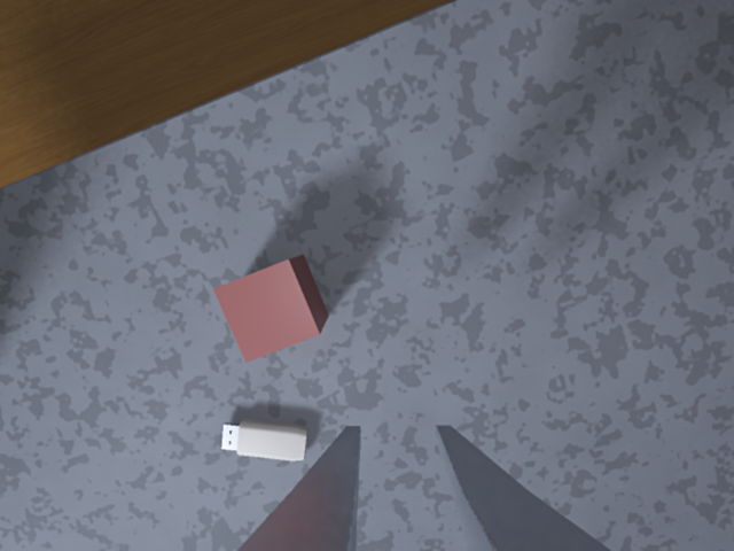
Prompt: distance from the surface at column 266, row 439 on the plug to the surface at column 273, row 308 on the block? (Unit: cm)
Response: 8.4 centimetres

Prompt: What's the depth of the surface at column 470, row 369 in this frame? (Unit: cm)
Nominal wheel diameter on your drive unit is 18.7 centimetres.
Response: 19.5 centimetres

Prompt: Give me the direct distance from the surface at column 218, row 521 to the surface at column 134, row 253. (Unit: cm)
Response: 16.1 centimetres

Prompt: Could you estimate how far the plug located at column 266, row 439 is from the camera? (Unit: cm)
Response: 19.2 centimetres

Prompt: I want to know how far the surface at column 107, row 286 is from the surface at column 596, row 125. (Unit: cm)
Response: 26.9 centimetres

